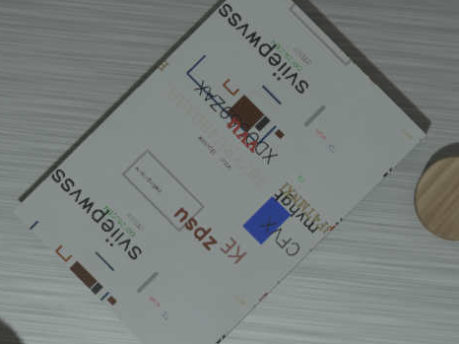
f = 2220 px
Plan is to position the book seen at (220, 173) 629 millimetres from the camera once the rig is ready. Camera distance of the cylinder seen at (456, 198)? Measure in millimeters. 1154 millimetres
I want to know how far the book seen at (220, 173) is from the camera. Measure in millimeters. 1158 millimetres
